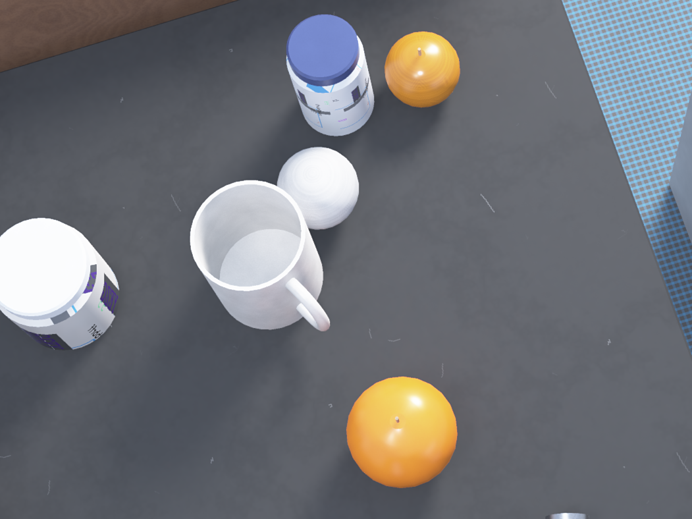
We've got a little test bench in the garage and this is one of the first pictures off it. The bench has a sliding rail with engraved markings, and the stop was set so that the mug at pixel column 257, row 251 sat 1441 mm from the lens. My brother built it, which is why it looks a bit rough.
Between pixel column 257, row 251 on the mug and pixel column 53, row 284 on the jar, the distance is 200 mm.
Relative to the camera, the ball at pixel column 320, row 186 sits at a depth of 1381 mm.
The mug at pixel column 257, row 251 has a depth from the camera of 1441 mm.
